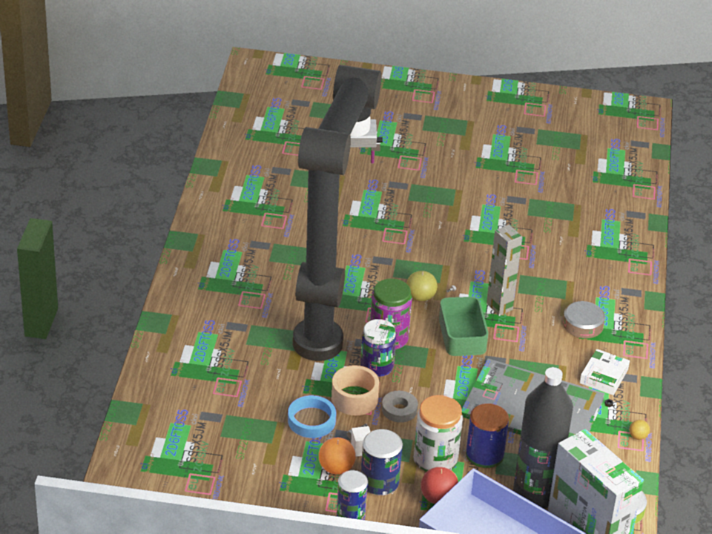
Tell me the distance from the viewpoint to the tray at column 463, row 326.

about 4.11 m

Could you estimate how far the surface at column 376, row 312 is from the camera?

about 3.99 m

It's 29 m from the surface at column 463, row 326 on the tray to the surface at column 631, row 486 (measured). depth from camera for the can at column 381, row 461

about 3.67 m

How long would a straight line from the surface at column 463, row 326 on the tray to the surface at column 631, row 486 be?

I think there's been a mix-up: it looks like 0.7 m, not 29 m.

